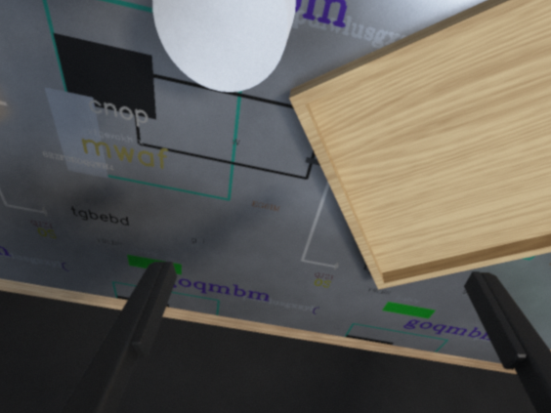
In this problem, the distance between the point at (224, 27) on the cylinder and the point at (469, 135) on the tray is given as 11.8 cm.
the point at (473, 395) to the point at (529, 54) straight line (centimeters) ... 48.9
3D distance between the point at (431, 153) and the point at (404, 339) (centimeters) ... 17.6
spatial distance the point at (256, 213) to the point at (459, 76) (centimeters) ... 12.1
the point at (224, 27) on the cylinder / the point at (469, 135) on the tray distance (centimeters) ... 11.8
